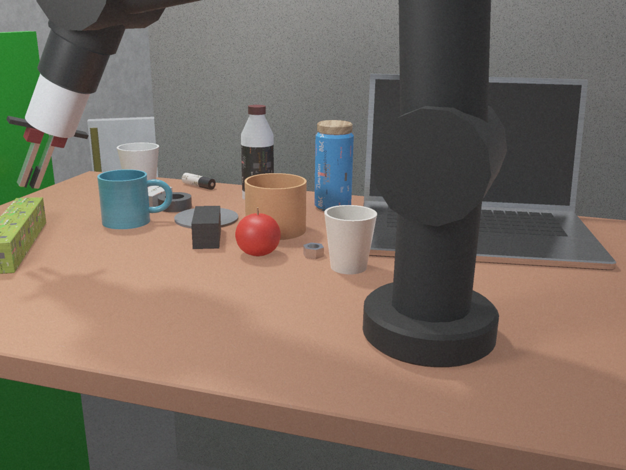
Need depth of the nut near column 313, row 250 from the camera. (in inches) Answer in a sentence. The depth of the nut near column 313, row 250 is 34.2 inches.
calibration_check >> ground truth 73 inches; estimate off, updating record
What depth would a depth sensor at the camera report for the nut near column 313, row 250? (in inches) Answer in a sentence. Along the camera's viewing axis, the nut near column 313, row 250 is 73 inches out.
